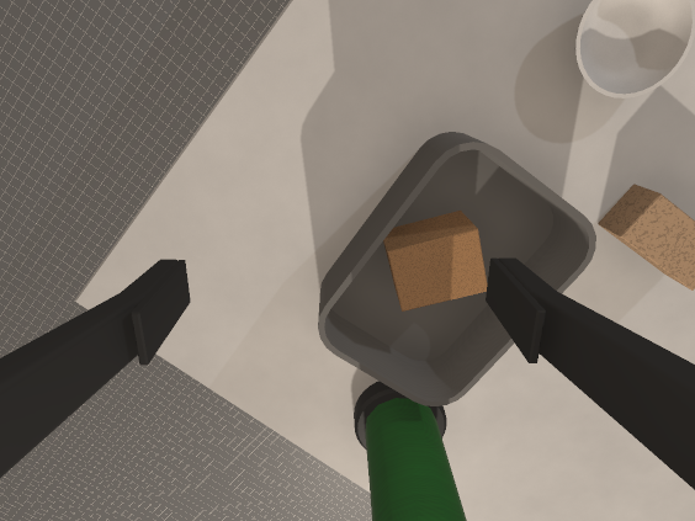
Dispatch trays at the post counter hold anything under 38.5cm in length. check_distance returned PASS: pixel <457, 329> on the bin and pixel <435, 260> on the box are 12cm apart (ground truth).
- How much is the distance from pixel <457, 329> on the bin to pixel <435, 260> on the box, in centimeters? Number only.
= 12
